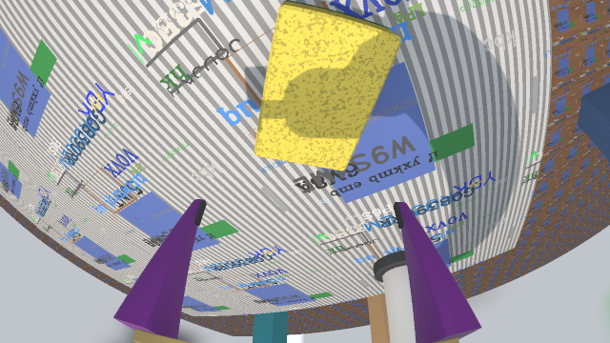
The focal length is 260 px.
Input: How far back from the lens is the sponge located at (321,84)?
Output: It's roughly 154 mm from the lens.
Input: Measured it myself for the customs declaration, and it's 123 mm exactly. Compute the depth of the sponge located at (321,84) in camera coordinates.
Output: The answer is 123 mm.
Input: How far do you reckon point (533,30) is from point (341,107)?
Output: It comes to 146 mm.
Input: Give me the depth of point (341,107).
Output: 132 mm.
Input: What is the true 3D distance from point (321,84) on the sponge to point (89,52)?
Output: Straight line: 157 mm.
